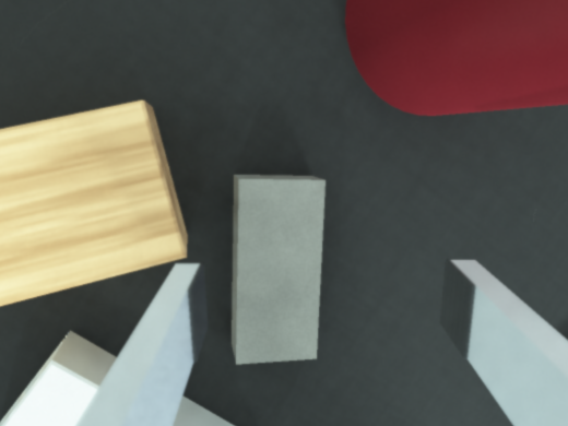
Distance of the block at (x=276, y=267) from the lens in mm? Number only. 147
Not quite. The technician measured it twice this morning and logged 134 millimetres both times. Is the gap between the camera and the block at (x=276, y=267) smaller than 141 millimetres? Yes.
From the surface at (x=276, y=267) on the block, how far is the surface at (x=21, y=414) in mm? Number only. 81
